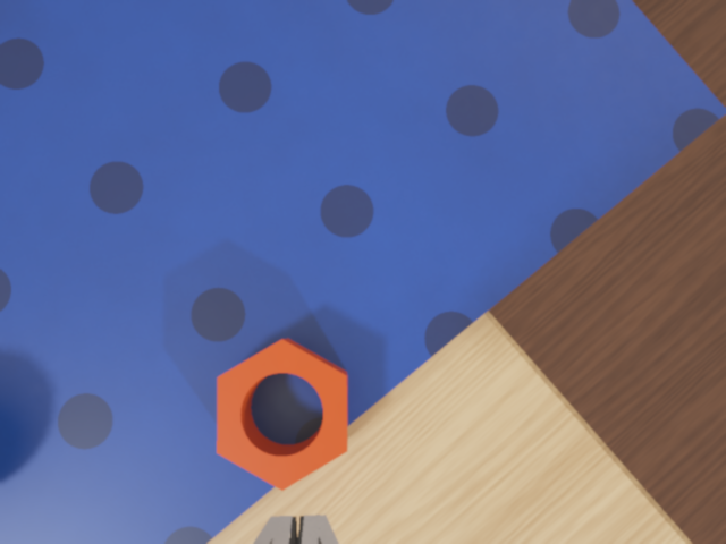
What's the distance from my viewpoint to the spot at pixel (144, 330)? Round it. 23 cm
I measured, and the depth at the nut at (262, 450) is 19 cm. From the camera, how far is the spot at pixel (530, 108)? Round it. 22 cm
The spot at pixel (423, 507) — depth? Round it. 21 cm
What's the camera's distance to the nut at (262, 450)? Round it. 19 cm
